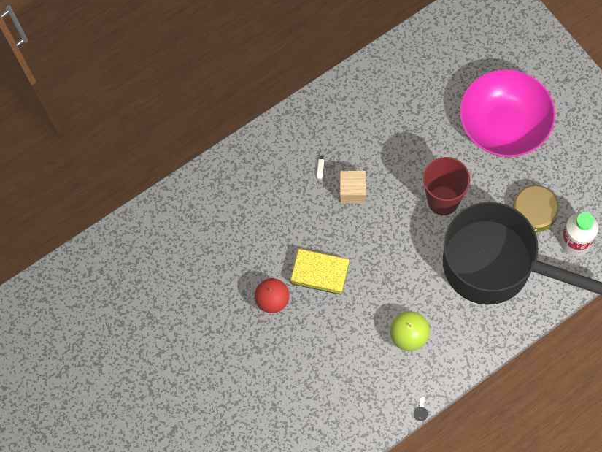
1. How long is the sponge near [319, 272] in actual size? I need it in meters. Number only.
0.1
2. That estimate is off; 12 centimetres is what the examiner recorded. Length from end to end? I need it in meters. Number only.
0.12
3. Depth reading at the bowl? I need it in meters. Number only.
3.24
